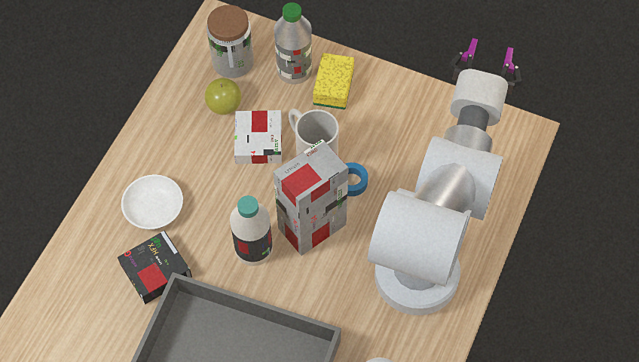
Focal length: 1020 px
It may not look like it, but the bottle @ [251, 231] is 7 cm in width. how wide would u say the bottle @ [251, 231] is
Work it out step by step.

True size = 7.0 cm (given)
No estimate is needed, so the answer is 7.0 cm.
